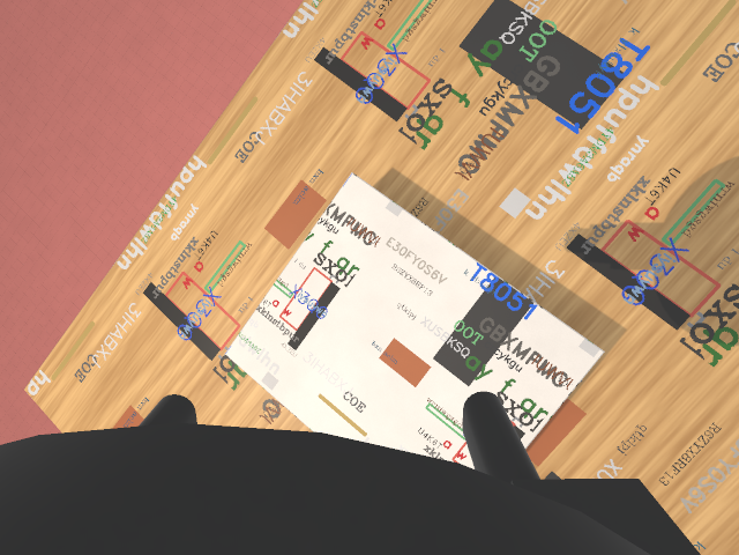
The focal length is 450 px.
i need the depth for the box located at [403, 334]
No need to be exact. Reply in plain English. The box located at [403, 334] sits about 12 inches away.
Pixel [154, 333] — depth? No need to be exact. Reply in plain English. 16 inches, roughly.
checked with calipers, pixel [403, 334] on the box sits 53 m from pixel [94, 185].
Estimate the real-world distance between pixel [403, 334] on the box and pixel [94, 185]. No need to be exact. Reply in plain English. It looks closer to 53 inches, so I'd double-check that 53 m.
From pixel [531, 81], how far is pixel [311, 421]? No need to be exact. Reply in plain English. My estimate is 12 inches.
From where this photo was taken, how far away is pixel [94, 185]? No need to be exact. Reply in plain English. Approximately 52 inches.
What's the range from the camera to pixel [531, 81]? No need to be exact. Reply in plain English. Roughly 13 inches from the viewpoint.
